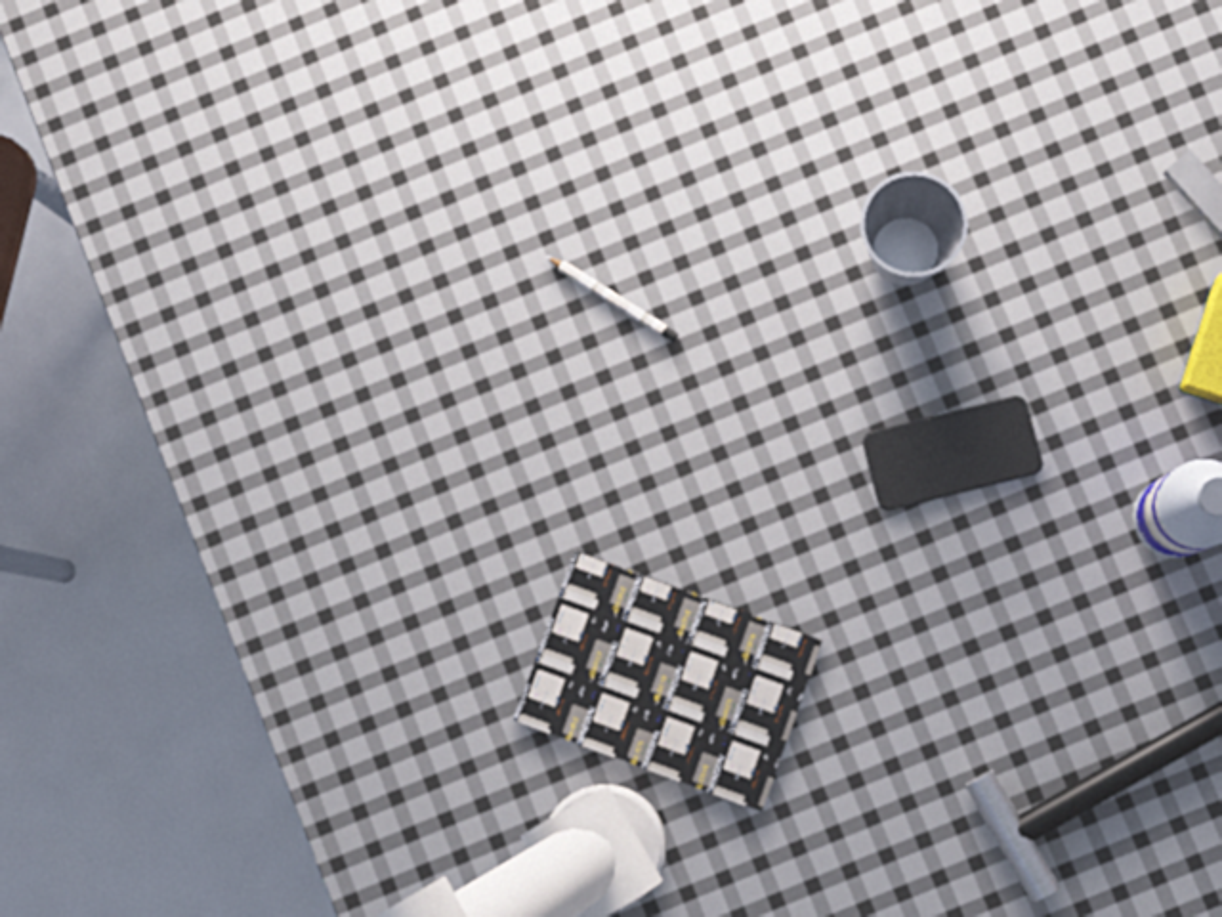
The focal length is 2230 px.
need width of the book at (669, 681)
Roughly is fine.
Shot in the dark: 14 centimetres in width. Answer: 15 centimetres.
